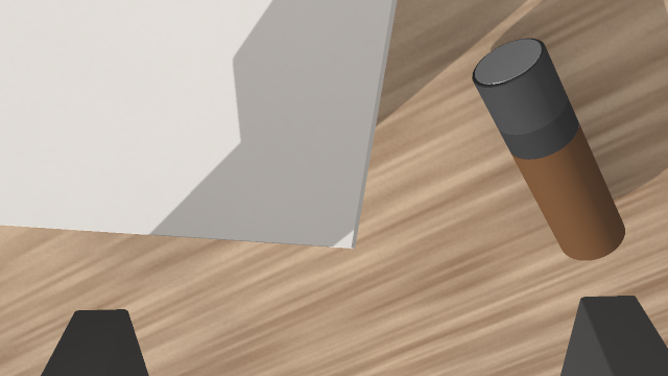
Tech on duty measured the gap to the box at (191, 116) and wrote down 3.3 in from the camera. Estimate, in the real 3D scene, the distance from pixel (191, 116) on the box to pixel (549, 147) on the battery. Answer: 2.3 in
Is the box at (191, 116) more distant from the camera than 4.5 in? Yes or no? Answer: no
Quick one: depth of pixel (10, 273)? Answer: 5.3 in
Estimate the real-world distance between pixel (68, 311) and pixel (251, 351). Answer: 1.6 in
